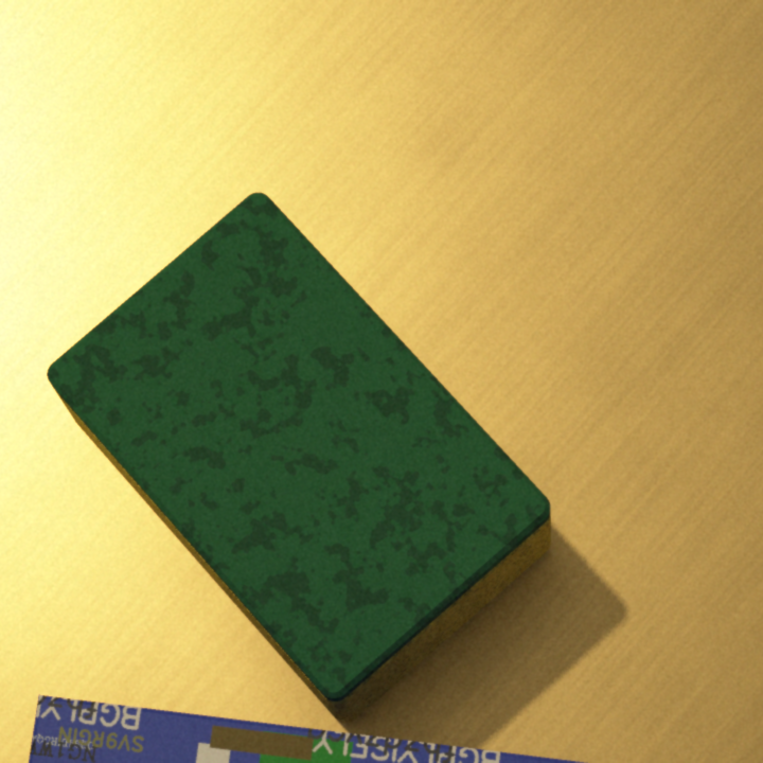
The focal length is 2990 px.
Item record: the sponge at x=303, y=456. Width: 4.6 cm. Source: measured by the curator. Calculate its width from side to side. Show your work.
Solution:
Physical size = 4.6 cm (given)
There's nothing to calculate: the width is 4.6 cm.
